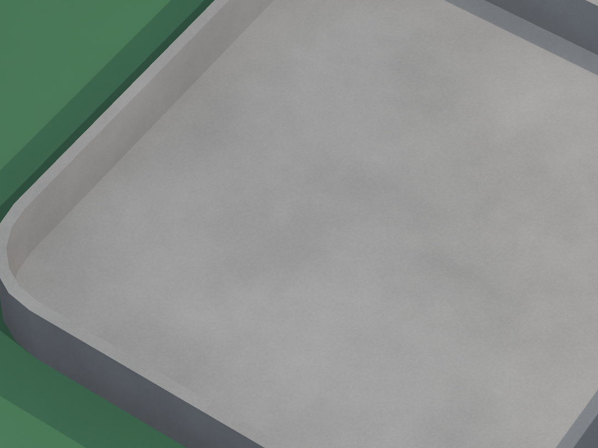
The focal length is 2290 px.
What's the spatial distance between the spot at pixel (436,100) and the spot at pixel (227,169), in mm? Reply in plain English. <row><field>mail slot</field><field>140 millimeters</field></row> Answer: About 91 millimeters.
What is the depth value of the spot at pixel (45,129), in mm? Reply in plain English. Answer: 905 millimeters or so.
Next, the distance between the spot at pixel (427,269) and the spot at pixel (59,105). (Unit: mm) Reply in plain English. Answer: That's roughly 166 millimeters.
